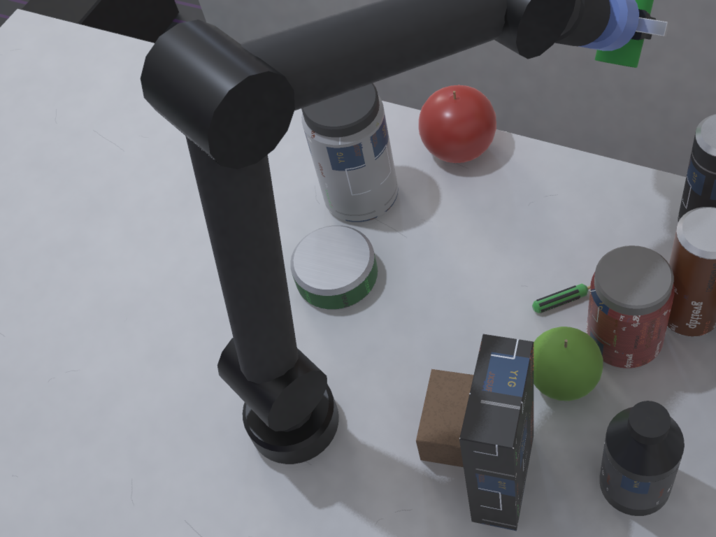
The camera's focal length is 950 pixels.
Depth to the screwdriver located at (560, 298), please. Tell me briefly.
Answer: About 90.6cm from the camera.
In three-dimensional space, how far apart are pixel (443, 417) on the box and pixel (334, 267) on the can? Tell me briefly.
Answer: The distance is about 20cm.
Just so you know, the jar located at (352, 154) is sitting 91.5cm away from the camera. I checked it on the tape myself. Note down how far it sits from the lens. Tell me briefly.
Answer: Depth: 91.5cm.
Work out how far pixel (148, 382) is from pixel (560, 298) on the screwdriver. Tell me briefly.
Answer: 40.8cm
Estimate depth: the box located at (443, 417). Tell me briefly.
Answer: It's 82.1cm away.
